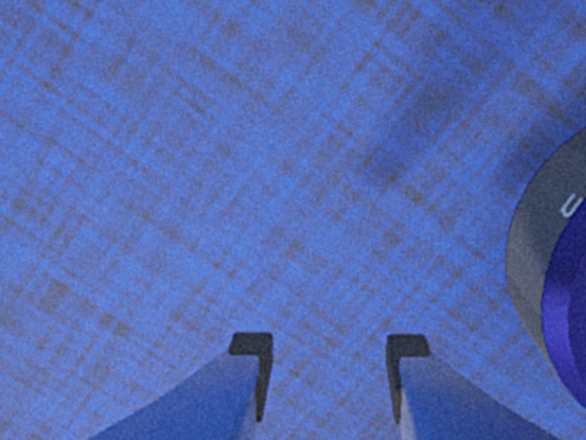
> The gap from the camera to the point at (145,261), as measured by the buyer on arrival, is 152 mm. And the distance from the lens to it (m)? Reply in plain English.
The camera sees the point at (145,261) at a depth of 0.152 m.
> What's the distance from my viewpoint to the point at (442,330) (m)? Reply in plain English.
The camera sees the point at (442,330) at a depth of 0.152 m.
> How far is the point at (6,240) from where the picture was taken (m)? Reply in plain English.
The depth of the point at (6,240) is 0.153 m.
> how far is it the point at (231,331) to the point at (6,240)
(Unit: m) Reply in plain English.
Taking depth into account, the point at (231,331) and the point at (6,240) are 0.07 m apart.
